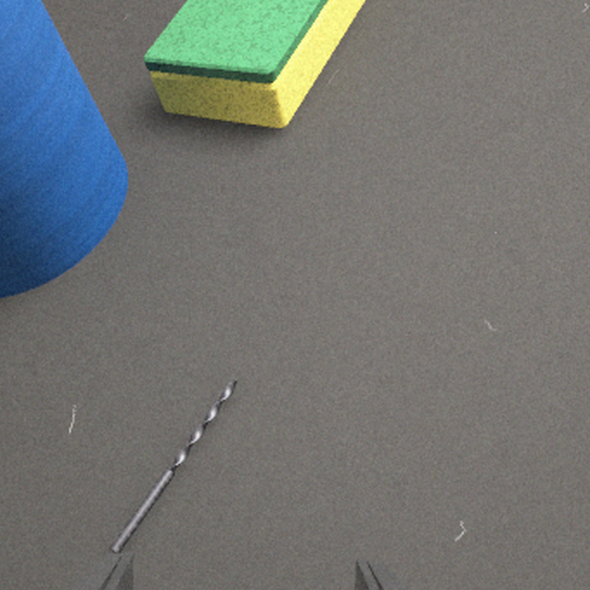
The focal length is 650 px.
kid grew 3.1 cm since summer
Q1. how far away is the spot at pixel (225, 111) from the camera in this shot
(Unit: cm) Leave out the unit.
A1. 26

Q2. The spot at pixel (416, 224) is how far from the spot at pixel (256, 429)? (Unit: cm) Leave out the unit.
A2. 8.5

